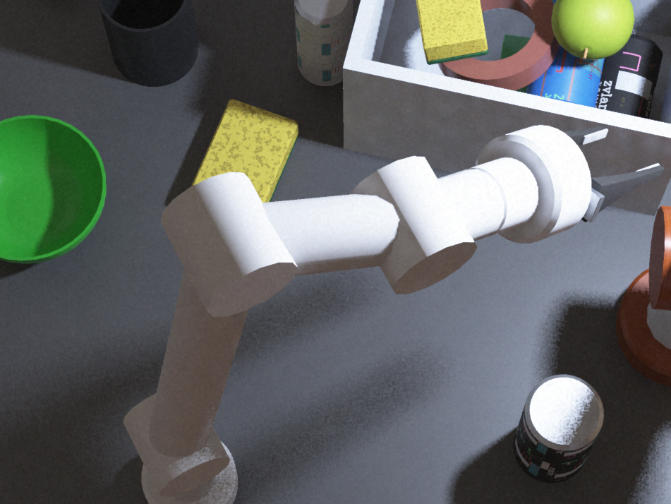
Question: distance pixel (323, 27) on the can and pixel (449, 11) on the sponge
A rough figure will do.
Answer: About 5 inches.

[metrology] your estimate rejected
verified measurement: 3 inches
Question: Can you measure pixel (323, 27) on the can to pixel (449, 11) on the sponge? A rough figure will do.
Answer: 3 inches.

